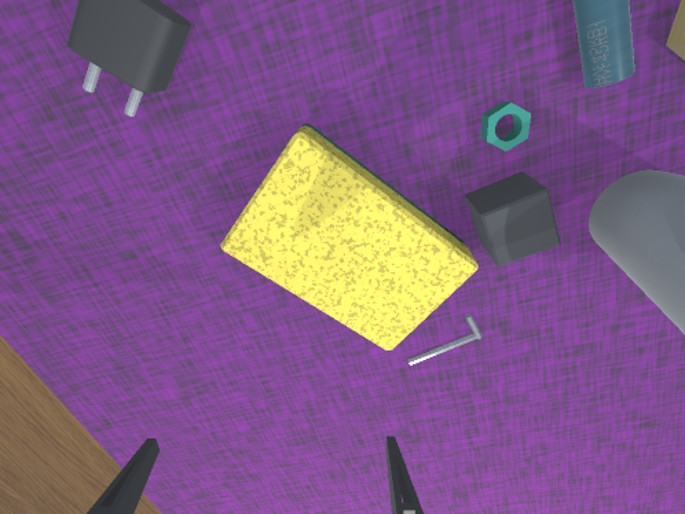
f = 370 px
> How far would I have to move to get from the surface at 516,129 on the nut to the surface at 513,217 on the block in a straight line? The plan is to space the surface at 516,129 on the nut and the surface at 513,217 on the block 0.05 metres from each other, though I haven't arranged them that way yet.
Looks like 0.04 metres.
